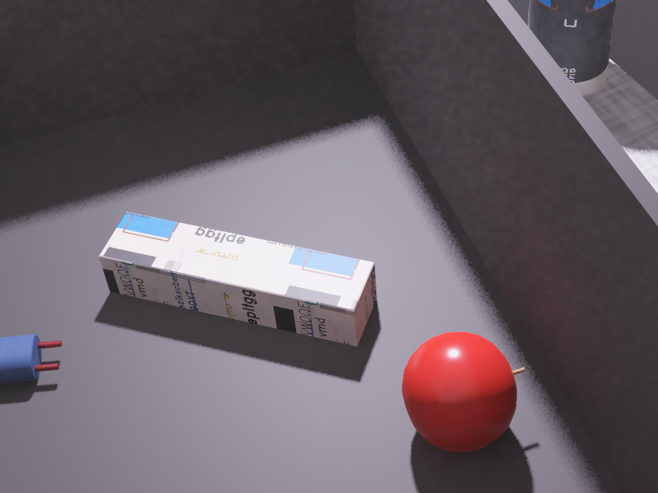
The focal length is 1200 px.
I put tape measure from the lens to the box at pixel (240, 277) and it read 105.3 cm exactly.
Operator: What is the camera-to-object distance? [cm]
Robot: 105.3 cm
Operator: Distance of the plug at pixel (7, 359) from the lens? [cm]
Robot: About 103.8 cm
